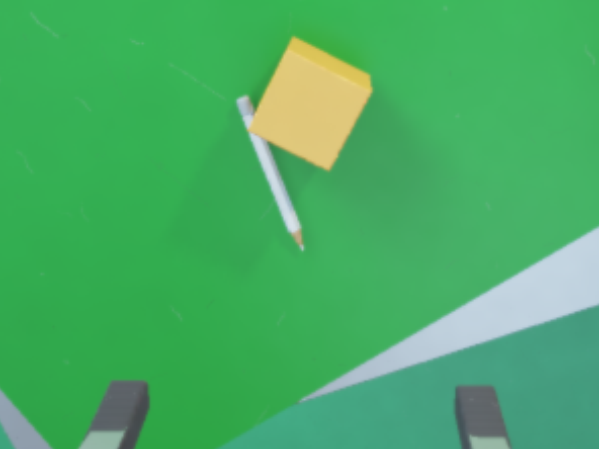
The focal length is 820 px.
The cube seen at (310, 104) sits 45 cm from the camera.
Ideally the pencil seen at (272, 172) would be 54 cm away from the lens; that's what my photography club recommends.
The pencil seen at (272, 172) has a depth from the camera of 51 cm.
